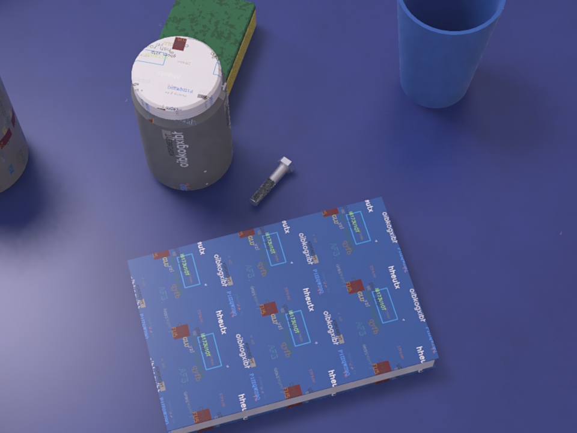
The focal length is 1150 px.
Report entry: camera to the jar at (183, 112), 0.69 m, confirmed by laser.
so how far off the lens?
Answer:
0.69 m
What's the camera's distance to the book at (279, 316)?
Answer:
0.716 m
